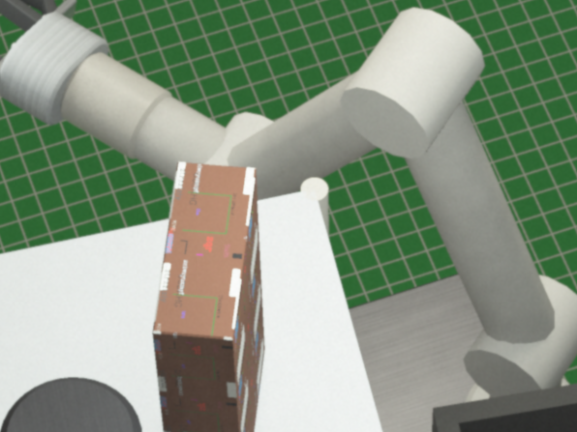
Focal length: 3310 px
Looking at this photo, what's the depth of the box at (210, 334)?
It's 147cm away.
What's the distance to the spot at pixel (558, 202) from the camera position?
I'd say 339cm.
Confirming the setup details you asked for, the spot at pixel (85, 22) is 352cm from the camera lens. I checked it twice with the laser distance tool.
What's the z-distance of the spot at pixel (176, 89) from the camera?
The depth is 347cm.
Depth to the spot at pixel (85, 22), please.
According to the information above, 352cm.
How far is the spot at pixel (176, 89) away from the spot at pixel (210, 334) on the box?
201cm
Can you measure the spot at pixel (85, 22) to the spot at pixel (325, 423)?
I get 192cm.
